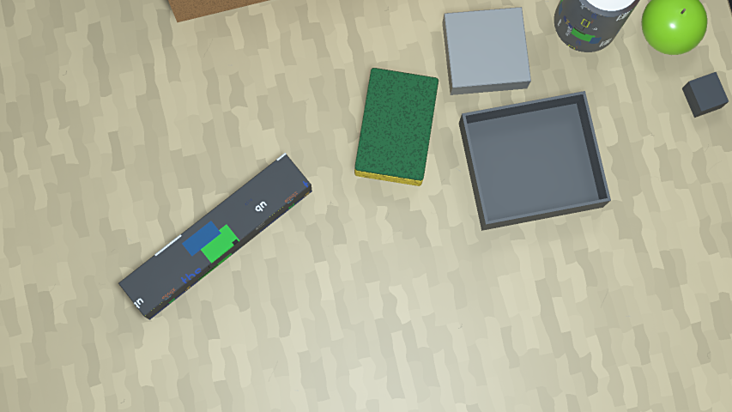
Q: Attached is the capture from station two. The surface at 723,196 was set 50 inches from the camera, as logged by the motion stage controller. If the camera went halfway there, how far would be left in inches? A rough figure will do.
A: 25 inches
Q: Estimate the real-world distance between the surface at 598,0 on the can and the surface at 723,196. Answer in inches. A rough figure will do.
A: About 10 inches
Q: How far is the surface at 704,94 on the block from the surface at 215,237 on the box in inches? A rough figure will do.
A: About 20 inches
